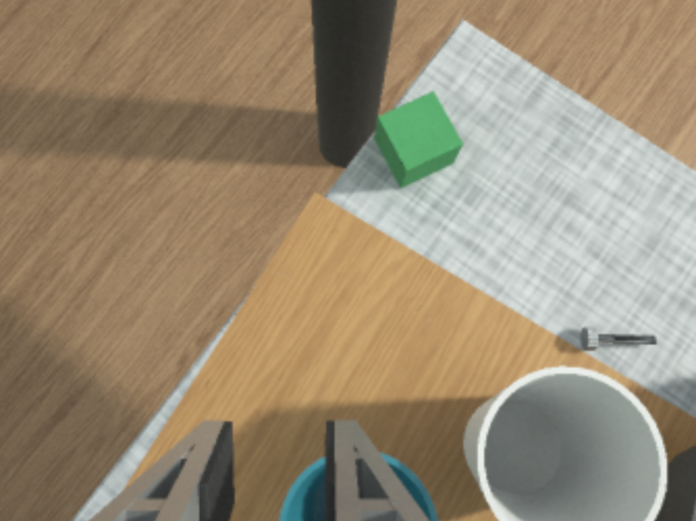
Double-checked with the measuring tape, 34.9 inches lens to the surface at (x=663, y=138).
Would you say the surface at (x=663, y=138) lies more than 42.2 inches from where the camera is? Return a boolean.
false
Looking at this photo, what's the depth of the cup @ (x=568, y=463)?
Depth: 12.4 inches.
